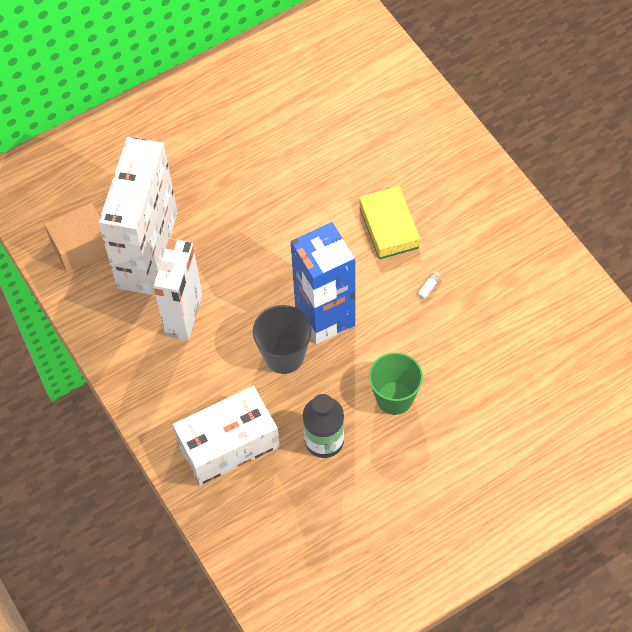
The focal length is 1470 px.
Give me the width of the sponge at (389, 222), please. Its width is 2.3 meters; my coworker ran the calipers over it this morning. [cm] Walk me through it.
2.3 meters can't be right, so I'll go by the picture.
Depth ≈ 233.7 cm
Opposite edges: (368, 230), (410, 214)
Size in the image = √((410 − 368)² + (230 − 214)²) = 45 px
True size = depth × size in the image ÷ focal length = 233.7 × 45 ÷ 1470 = 7.2 cm
